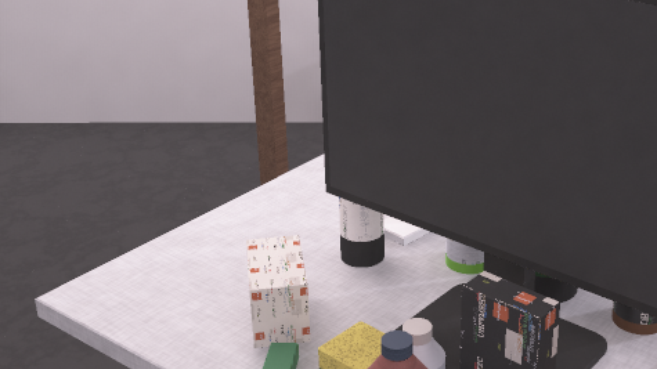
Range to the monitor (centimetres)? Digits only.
97.5
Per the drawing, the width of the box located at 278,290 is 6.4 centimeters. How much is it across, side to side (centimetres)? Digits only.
6.4
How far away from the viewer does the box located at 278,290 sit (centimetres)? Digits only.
108.9
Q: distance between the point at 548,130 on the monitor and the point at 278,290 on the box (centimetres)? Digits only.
36.7
